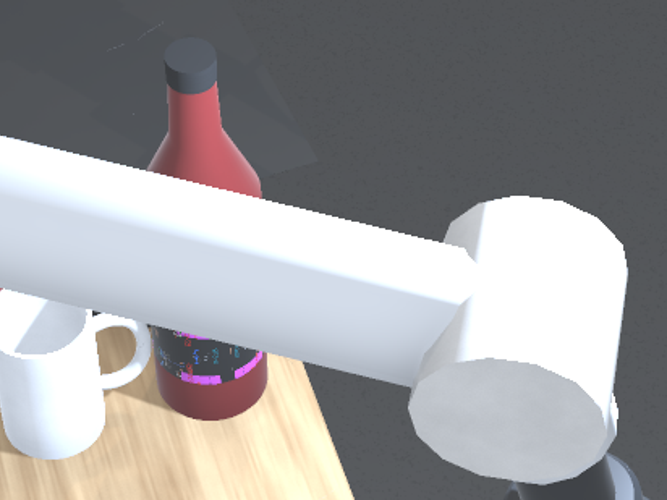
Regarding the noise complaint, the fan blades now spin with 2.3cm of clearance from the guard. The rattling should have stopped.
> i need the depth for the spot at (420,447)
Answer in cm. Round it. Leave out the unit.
248
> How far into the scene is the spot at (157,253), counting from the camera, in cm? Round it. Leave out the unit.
101
